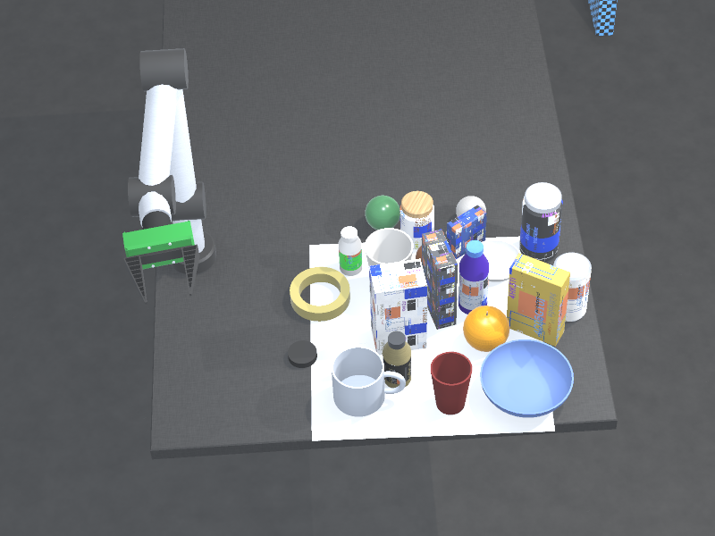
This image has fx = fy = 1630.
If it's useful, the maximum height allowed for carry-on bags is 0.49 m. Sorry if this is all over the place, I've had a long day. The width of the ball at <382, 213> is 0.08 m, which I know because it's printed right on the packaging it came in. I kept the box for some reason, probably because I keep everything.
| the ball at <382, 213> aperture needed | 0.08 m |
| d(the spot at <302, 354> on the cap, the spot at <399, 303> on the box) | 0.27 m |
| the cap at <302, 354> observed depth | 3.63 m |
